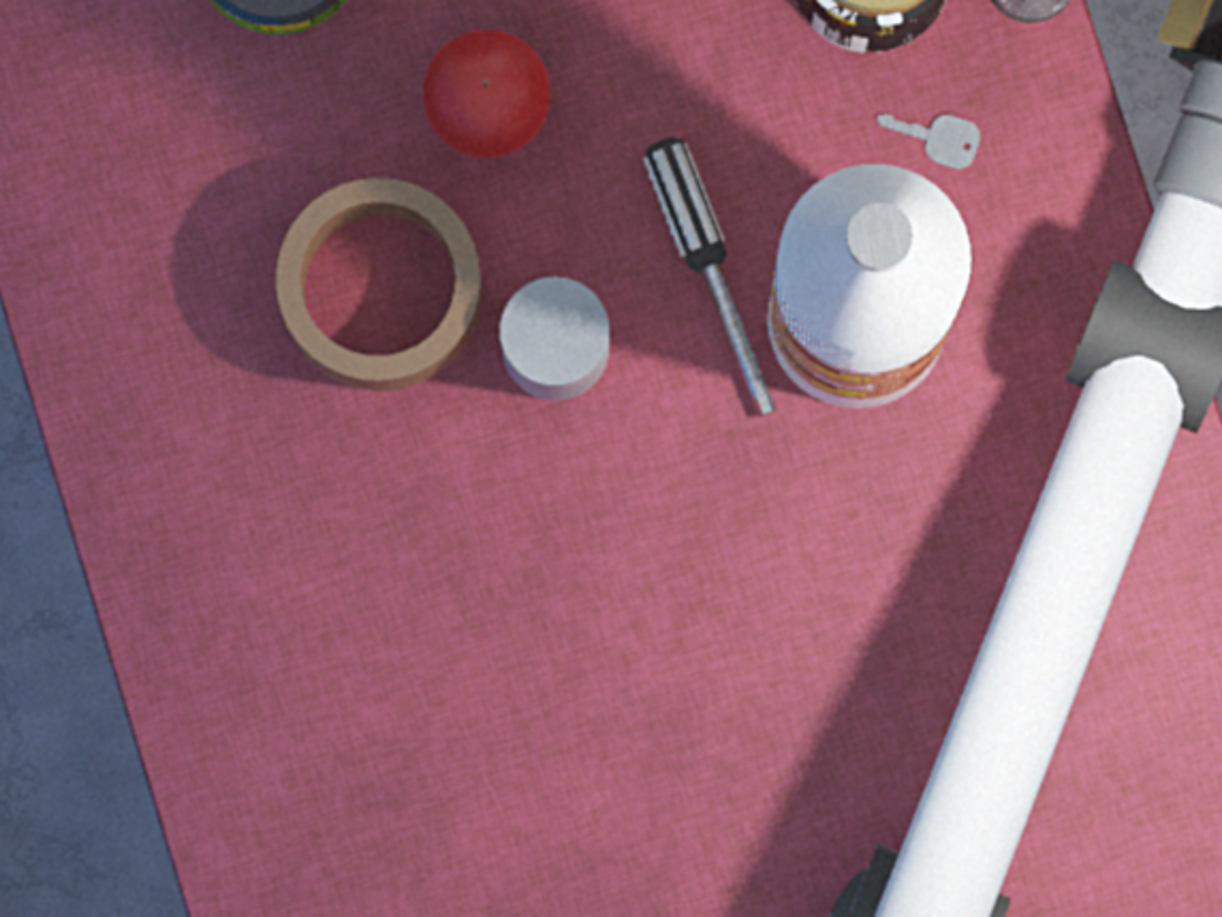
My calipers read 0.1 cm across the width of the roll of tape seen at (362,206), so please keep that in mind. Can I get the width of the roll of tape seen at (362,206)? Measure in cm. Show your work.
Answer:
0.1 cm can't be right, so I'll go by the picture.
Depth: about 353.4 cm
Opposite edges: (278, 284), (479, 284)
Span in pixels = 479 - 278 = 201 px
Focal length: about 7250 px
Physical span = depth * span in pixels / focal length = 353.4 * 201 / 7250 = 9.8 cm
